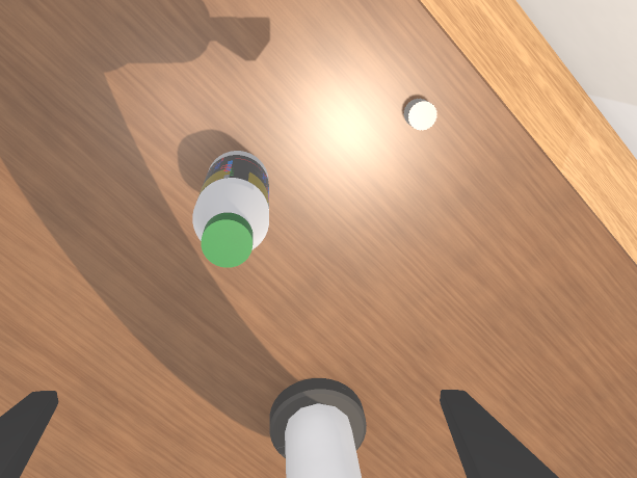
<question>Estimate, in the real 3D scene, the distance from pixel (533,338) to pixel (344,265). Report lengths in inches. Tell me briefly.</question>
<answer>Approximately 7.5 in.</answer>
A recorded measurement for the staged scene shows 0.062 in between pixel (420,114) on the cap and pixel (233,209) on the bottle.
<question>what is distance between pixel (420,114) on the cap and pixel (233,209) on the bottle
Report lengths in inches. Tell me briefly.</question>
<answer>About 6.8 in, going by the photo. Is 0.062 in a typo?</answer>
